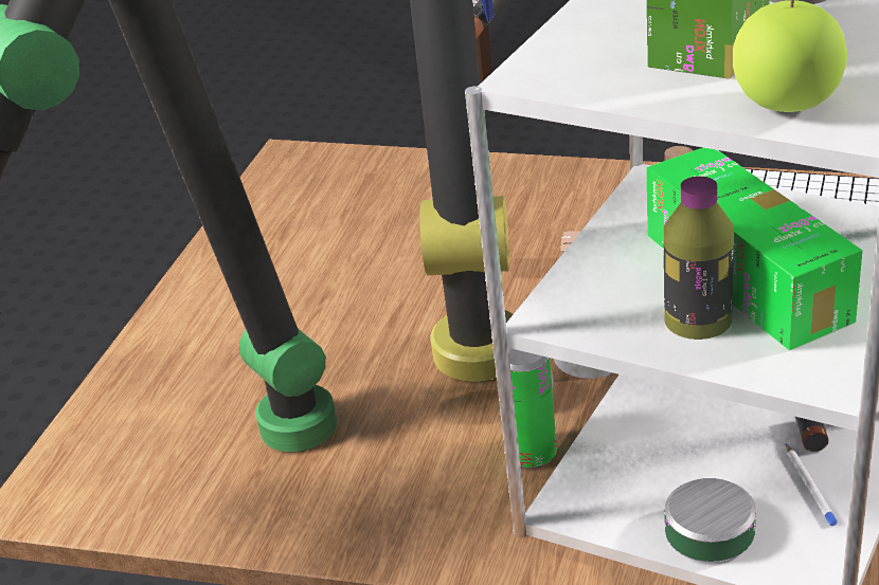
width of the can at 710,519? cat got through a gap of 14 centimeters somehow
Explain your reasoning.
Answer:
Depth ≈ 127.0 cm
Endpoints: (665, 520), (755, 520)
Apparent span = 755 - 665 = 90 px
Focal length ≈ 1380 px
True span = depth × apparent span / focal length = 127.0 × 90 / 1380 = 8.3 cm
